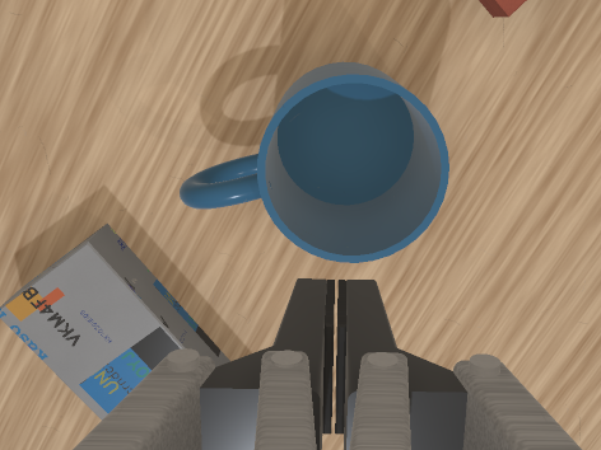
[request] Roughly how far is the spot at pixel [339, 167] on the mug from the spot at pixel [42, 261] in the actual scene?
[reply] Somewhere around 153 millimetres.
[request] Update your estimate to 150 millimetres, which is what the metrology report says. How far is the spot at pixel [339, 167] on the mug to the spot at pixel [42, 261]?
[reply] Straight line: 150 millimetres.
